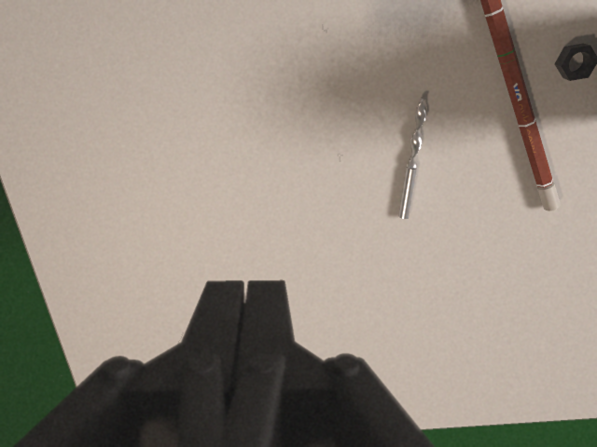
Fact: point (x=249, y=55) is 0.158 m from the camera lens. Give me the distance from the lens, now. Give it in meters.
The stated value is 0.158 m.
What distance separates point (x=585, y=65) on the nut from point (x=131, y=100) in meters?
Straight line: 0.137 m.
